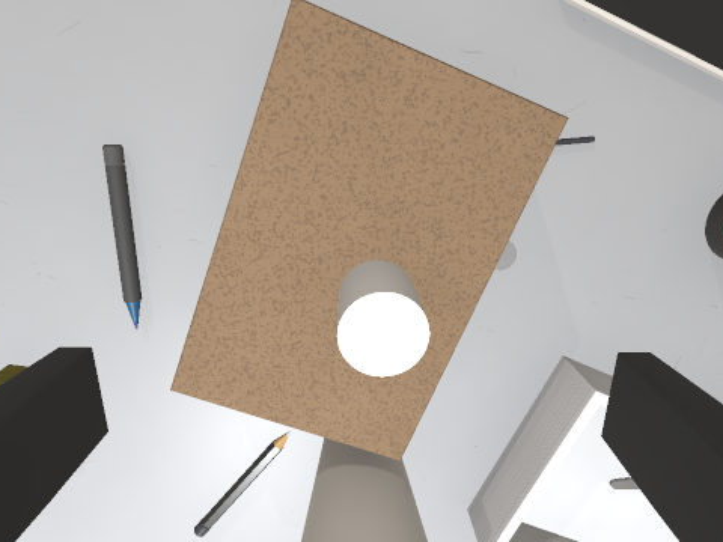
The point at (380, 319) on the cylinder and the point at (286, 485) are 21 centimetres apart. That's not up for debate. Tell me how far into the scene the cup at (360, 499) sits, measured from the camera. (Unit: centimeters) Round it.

23

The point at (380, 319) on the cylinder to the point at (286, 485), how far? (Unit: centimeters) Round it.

21

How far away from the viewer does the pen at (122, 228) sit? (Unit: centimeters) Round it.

26

